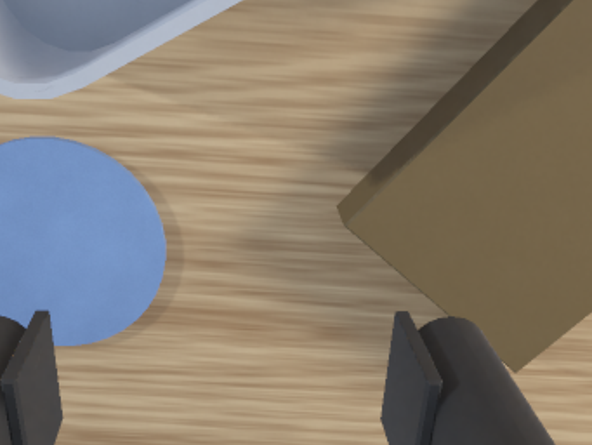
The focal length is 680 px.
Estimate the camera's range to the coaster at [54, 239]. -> roughly 28 cm
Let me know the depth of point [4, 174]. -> roughly 27 cm
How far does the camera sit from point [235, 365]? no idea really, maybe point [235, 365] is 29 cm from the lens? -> roughly 32 cm
